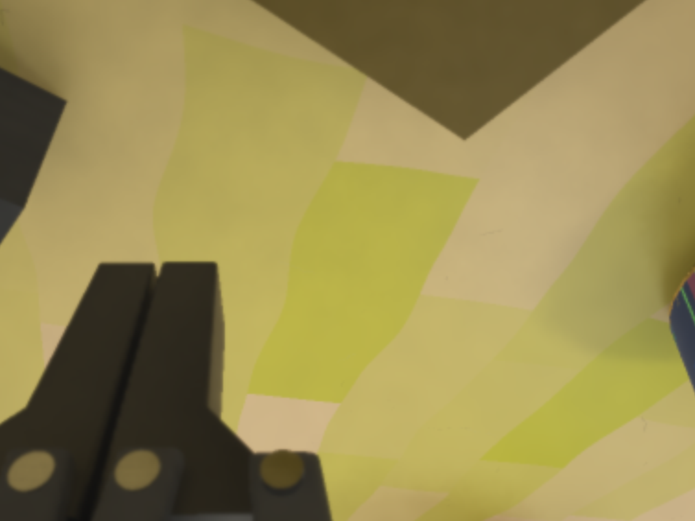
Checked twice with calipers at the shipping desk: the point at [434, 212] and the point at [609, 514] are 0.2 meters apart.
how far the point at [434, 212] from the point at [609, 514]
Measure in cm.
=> 20
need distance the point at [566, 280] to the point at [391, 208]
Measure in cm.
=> 4.6
